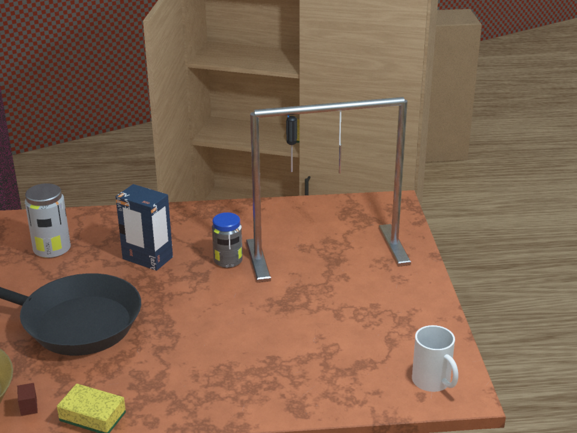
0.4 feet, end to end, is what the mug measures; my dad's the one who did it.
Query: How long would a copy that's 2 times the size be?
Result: Going by the figure you gave, it's 0.8 feet.
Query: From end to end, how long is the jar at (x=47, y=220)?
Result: 0.6 feet.
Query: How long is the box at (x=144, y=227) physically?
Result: 0.6 feet.
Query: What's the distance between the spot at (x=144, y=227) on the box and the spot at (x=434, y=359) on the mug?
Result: I get 2.4 feet.
